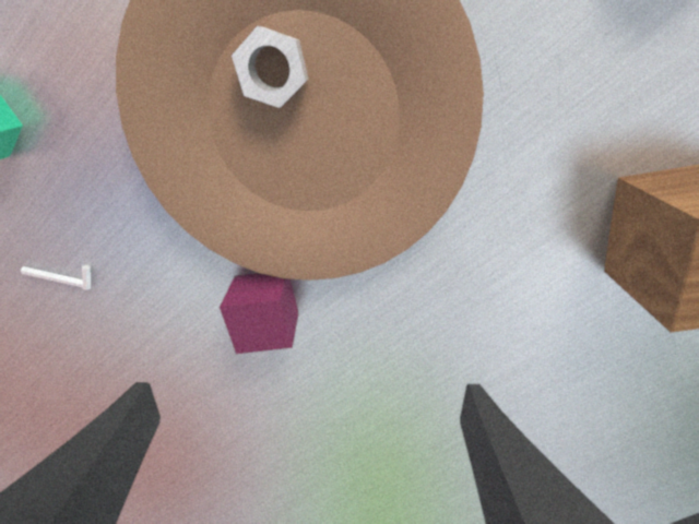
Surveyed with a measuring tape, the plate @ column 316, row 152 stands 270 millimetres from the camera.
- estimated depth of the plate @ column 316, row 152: 270 millimetres
